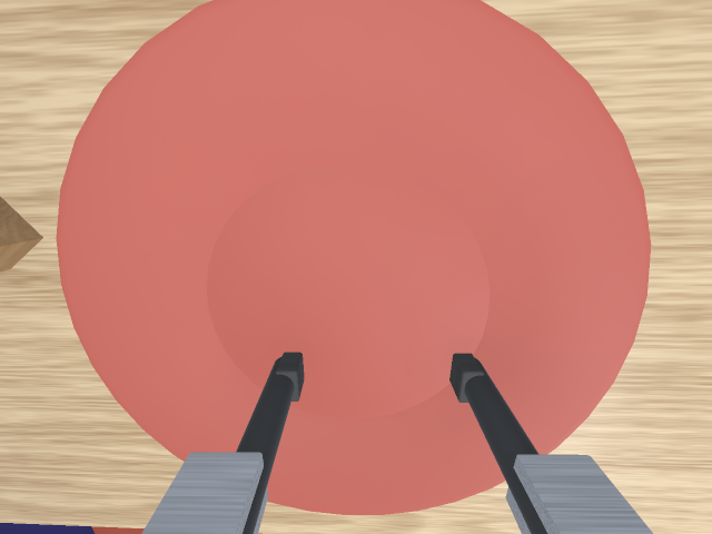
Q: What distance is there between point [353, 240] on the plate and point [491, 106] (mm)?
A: Between point [353, 240] on the plate and point [491, 106], the distance is 73 mm.
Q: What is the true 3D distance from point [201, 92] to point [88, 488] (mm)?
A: A string stretched from point [201, 92] to point [88, 488] would measure 287 mm.
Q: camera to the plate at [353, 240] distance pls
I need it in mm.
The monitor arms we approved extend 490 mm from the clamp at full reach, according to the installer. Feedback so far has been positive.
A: In camera coordinates, the plate at [353, 240] has a depth of 129 mm.
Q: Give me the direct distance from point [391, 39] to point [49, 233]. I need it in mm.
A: The straight-line distance between point [391, 39] and point [49, 233] is 180 mm.
